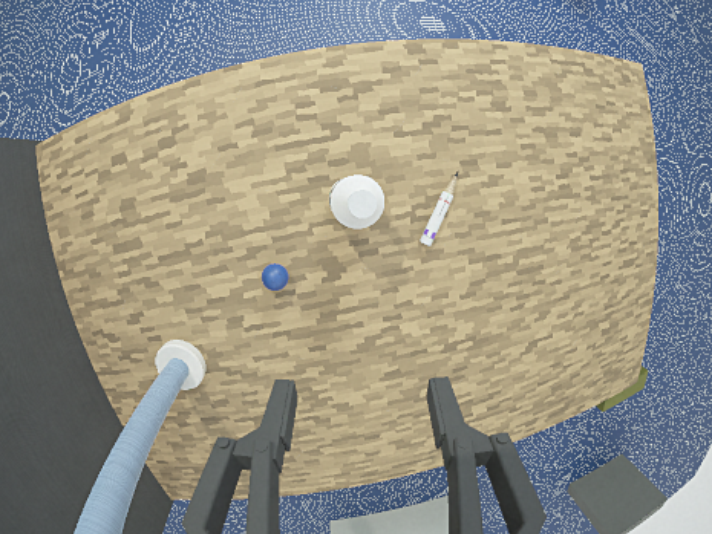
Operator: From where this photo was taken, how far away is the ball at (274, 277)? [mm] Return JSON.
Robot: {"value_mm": 463}
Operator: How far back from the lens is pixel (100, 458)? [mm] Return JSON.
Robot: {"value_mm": 435}
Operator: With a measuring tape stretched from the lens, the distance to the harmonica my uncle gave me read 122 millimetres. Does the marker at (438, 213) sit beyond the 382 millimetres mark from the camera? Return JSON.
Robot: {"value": true}
